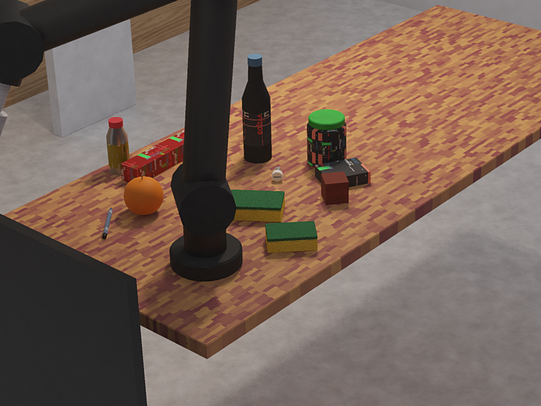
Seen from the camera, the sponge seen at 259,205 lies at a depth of 8.3 feet.
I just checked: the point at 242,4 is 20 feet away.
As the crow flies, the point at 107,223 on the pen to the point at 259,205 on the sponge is 1 foot.
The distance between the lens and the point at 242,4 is 20 feet.
